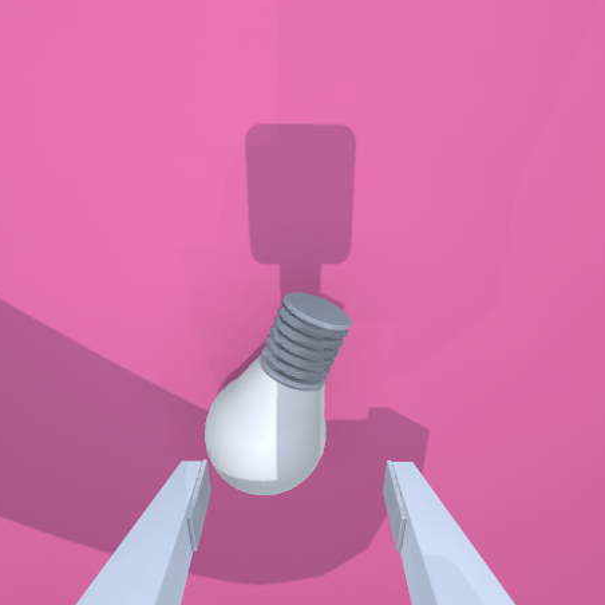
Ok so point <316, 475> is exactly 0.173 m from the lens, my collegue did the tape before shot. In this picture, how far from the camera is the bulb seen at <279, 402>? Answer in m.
Around 0.119 meters.
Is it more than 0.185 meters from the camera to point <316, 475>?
No.
